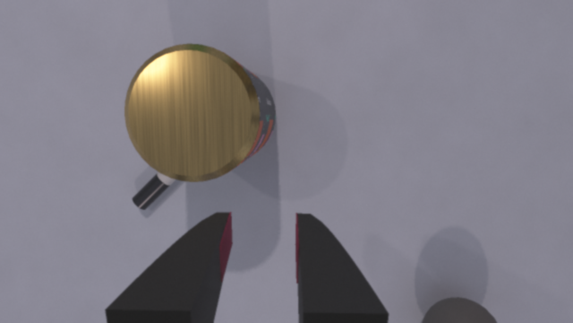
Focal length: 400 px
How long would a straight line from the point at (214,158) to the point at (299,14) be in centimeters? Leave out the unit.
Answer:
15.4
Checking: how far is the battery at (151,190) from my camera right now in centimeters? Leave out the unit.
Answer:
31.8
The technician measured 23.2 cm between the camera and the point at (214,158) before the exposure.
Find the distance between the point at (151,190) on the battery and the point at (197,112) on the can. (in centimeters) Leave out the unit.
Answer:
14.1
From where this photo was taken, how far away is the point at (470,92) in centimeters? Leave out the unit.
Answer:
33.4
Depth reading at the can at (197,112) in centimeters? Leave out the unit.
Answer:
23
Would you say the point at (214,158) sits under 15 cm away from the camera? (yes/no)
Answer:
no
